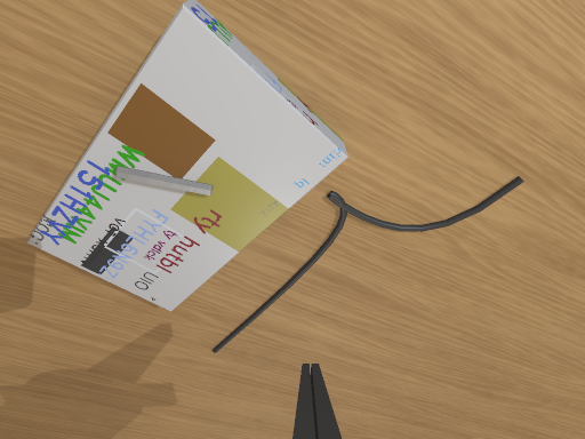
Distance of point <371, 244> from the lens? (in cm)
22
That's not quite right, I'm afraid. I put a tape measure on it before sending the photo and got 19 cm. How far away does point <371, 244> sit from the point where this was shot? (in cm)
19
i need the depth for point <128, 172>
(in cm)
13.6
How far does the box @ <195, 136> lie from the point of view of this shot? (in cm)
13.1
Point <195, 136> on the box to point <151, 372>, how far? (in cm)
20.5
